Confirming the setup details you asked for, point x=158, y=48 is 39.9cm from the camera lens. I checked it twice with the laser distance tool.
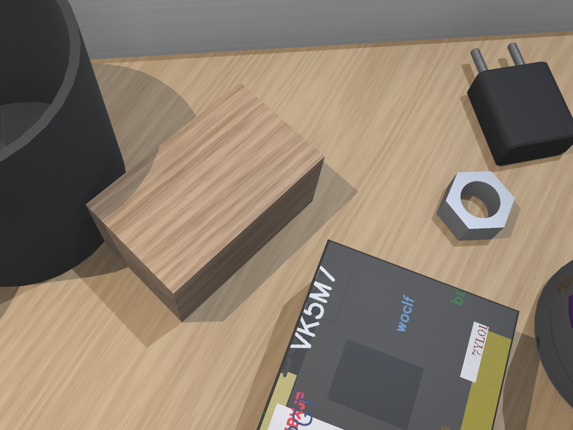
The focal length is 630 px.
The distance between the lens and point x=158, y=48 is 39.9cm.
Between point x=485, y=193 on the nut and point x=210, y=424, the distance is 20.2cm.
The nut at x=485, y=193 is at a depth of 37.3cm.
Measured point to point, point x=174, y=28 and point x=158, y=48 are 2.1cm apart.
